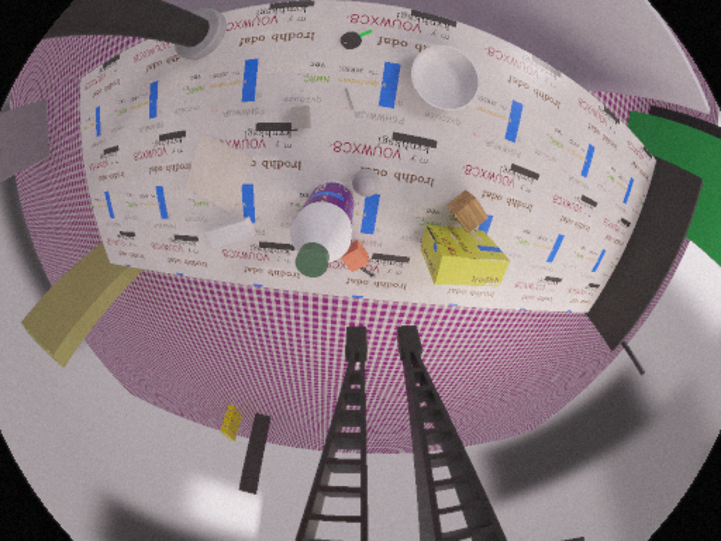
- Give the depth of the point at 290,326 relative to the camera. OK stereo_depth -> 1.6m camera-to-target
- According to the information above, 1.6m.
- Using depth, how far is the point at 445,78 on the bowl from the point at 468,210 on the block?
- 0.201m
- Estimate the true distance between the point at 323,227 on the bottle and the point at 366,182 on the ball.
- It comes to 0.119m.
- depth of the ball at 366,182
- The depth is 0.316m.
